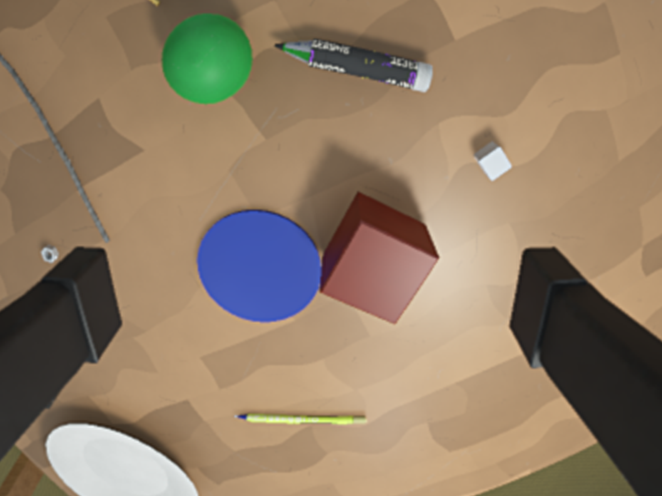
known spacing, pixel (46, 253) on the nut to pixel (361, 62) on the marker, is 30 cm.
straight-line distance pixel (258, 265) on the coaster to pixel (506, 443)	32 cm.
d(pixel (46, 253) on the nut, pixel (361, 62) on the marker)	30 cm.
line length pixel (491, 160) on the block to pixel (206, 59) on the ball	19 cm.
